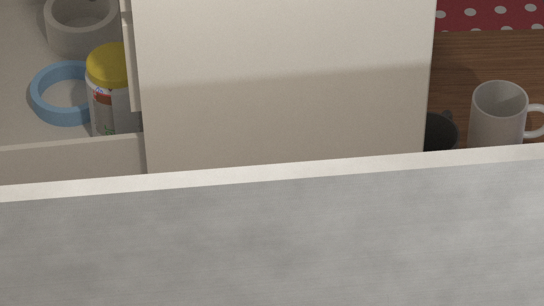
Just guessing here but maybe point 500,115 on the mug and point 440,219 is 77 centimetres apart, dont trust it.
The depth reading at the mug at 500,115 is 205 centimetres.
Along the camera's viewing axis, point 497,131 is 198 centimetres out.
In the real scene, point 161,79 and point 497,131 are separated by 56 centimetres, point to point.
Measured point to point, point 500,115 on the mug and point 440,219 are 68 centimetres apart.
